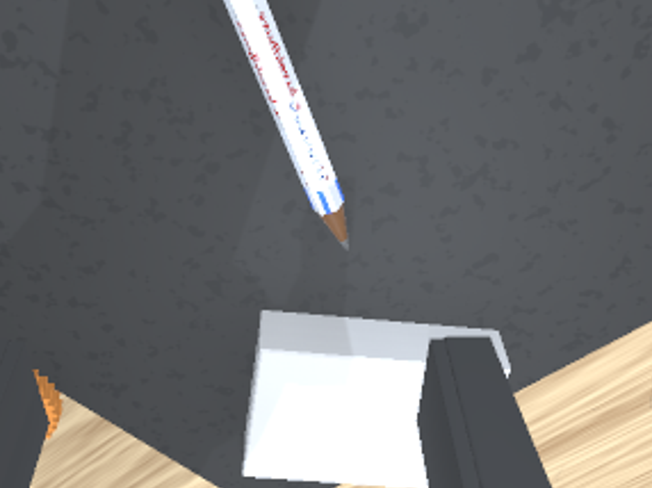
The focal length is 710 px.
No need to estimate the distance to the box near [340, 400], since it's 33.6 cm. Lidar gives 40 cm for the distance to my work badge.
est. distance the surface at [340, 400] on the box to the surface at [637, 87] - 18.4 cm.
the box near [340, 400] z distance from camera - 33.6 cm.
